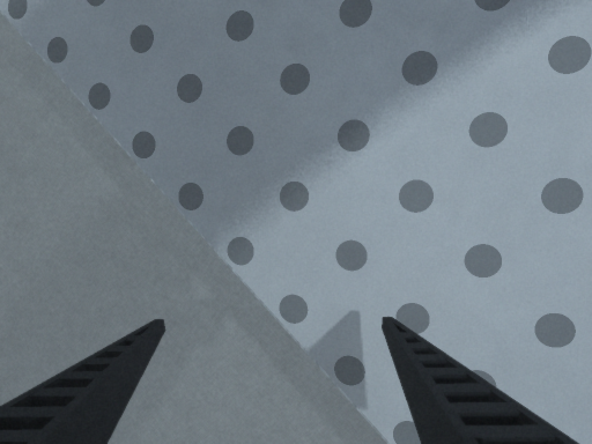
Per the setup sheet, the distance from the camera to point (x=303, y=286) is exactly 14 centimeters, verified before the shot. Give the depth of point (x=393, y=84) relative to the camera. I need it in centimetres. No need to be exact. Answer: 13 centimeters.
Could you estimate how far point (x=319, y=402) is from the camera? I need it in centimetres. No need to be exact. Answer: 87 centimeters from the camera.
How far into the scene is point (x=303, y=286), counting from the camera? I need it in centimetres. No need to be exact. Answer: It's 14 centimeters, as stated.
